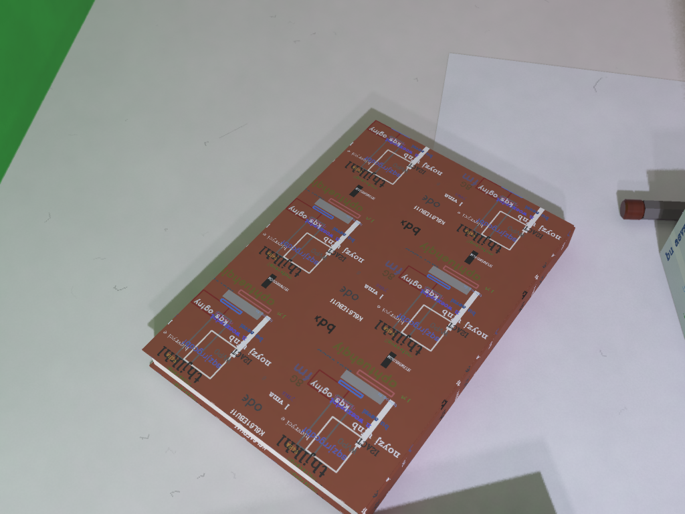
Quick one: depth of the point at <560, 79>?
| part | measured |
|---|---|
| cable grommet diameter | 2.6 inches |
around 18.5 inches

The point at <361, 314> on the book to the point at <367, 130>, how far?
around 4.5 inches

